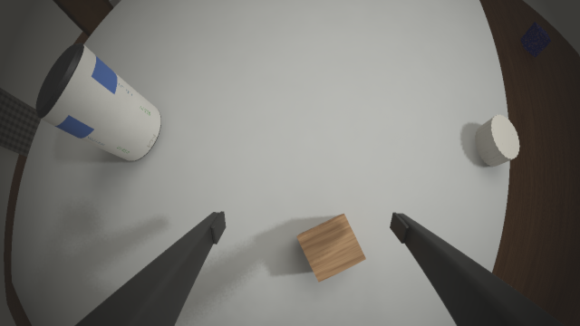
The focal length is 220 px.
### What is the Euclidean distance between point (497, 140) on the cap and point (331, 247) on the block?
roughly 176 mm

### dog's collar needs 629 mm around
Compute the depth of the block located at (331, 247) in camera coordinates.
roughly 127 mm

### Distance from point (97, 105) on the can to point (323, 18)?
roughly 247 mm

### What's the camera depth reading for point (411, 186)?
roughly 162 mm

